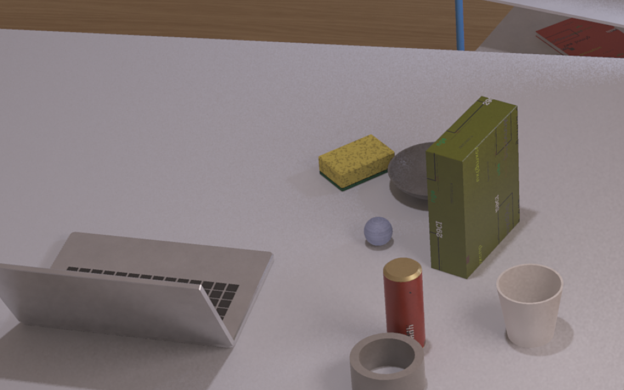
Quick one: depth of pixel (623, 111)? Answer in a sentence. It's roughly 3.49 m from the lens.
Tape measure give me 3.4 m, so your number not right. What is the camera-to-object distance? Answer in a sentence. That's 3.4 m.
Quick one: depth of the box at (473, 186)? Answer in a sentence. The depth is 3.01 m.
